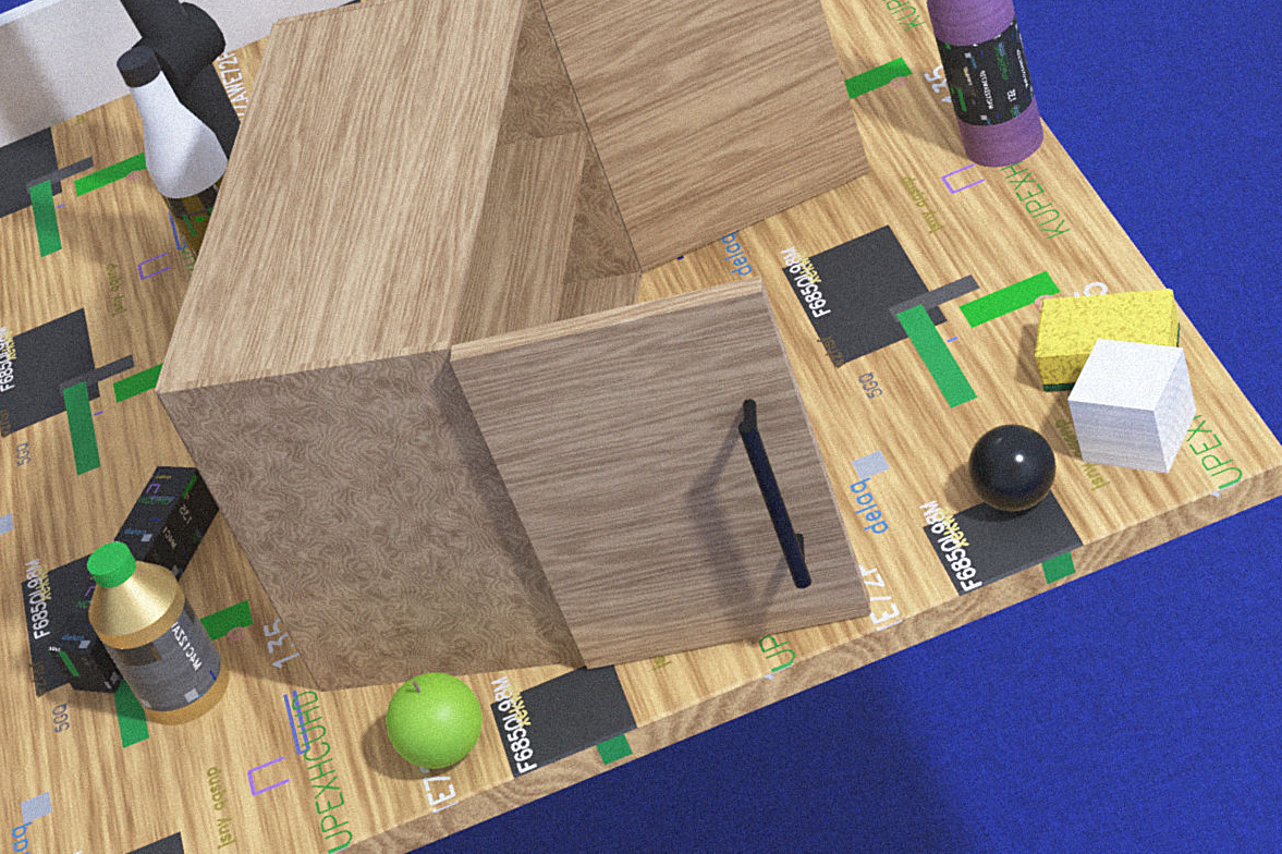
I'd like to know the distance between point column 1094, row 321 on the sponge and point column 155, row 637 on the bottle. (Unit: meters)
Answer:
0.67 metres
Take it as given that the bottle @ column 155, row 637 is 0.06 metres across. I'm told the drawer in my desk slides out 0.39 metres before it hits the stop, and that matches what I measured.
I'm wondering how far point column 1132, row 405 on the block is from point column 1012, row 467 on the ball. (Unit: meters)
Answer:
0.08 metres
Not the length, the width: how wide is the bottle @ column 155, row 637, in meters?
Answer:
0.06 metres
